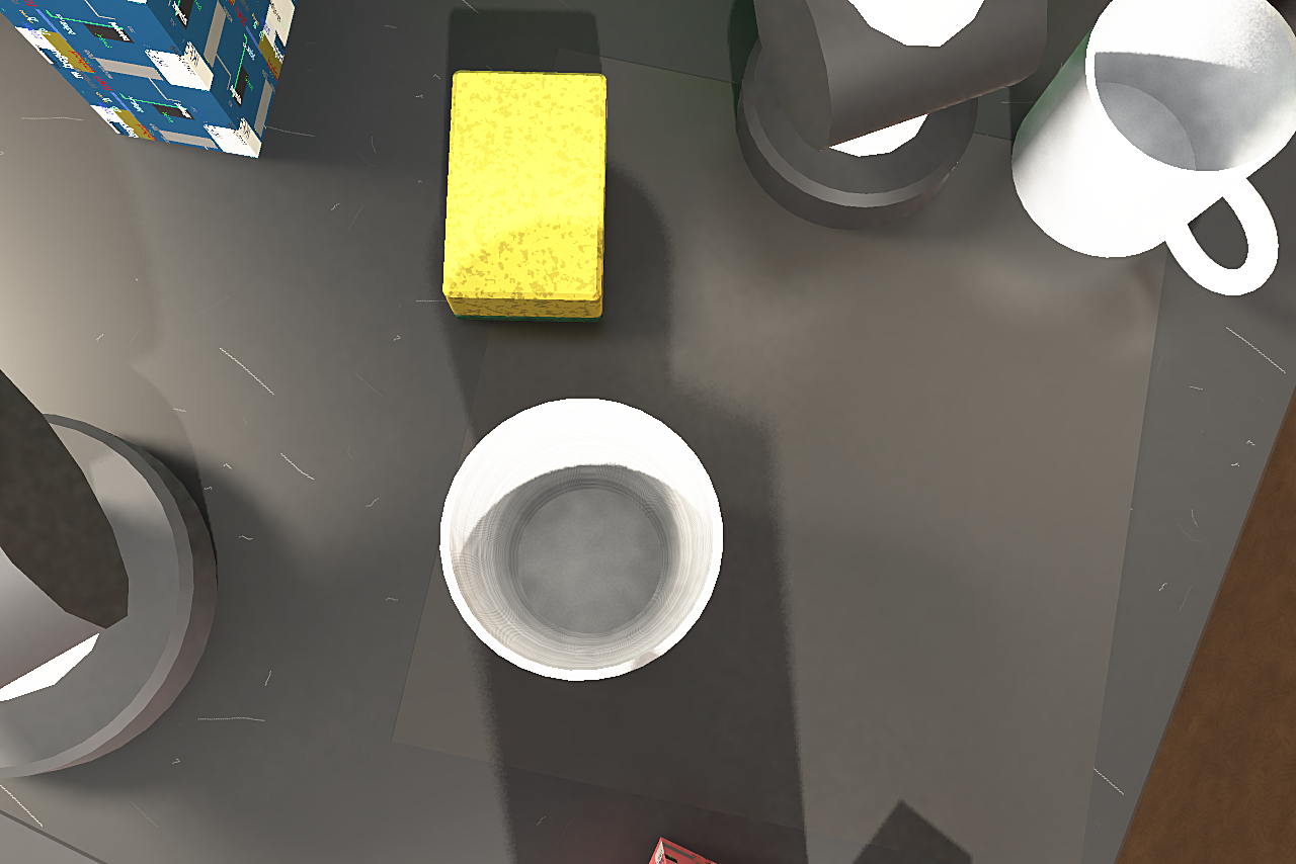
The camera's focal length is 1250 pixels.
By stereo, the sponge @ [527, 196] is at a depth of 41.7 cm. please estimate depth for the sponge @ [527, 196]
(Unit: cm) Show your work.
Distance: about 41.7 cm, as given
So the depth is 41.7 cm.
